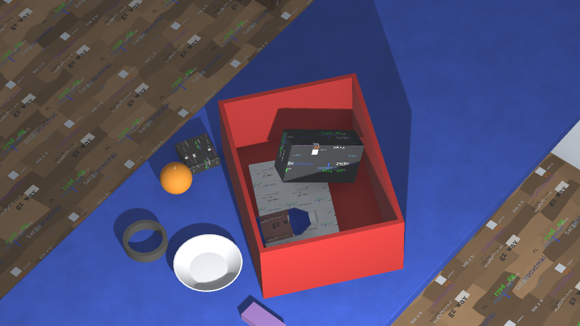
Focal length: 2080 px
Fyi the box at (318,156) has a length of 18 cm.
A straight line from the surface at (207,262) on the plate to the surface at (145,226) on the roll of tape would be 16 cm long.
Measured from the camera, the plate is 439 cm away.
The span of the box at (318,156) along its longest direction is 18 cm.
